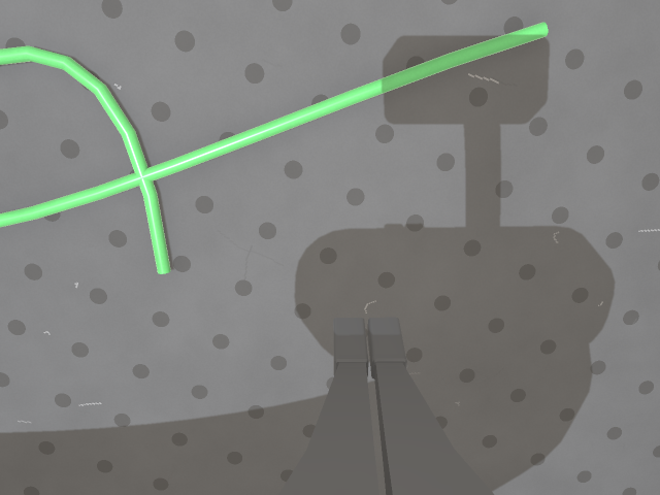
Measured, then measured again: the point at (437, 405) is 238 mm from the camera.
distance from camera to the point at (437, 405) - 238 mm.
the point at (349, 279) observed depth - 218 mm.
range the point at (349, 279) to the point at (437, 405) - 80 mm.
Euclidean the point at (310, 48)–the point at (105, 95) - 82 mm.
